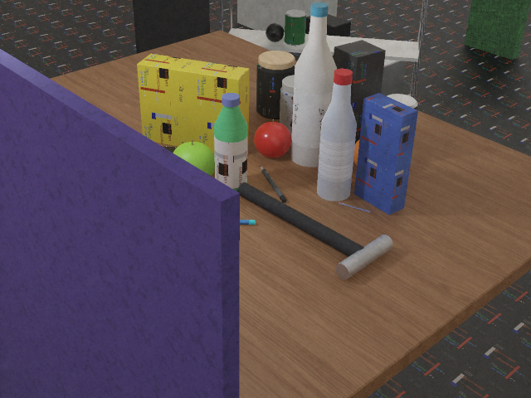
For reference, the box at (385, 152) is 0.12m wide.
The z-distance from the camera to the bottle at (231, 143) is 1.62m.
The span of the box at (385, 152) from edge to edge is 0.12m.
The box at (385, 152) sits 1.59m from the camera.
